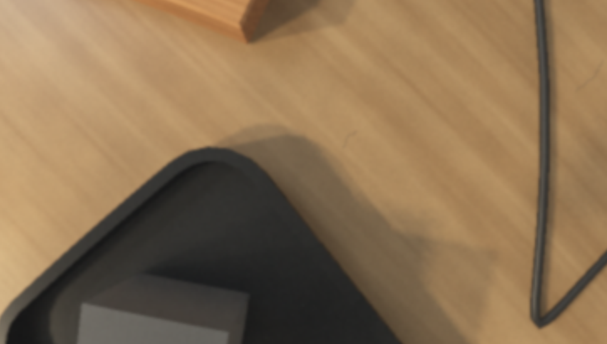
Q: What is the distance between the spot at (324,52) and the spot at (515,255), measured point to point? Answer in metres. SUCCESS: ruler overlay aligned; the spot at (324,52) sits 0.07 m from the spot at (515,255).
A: 0.07 m
